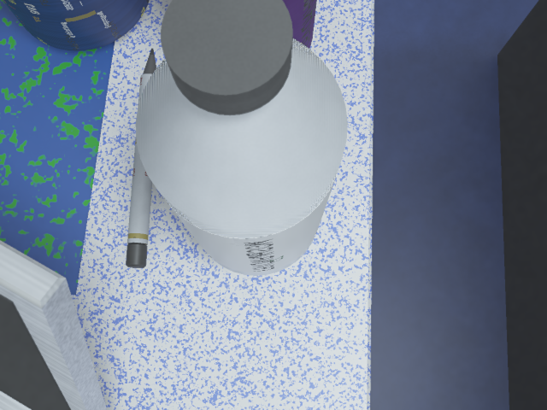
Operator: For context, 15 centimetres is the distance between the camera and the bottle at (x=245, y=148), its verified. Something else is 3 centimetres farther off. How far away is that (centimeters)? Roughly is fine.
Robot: 18 centimetres
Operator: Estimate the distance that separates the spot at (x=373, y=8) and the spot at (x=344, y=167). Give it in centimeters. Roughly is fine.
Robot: about 8 centimetres
